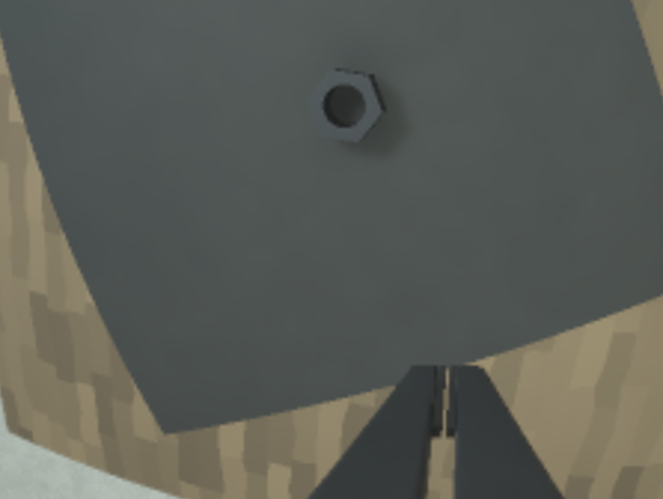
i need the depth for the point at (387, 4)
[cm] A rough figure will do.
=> Around 33 centimetres.
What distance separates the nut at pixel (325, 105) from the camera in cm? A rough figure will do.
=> Around 34 centimetres.
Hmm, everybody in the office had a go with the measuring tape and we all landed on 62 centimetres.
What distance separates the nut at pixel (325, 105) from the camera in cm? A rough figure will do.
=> 62 centimetres.
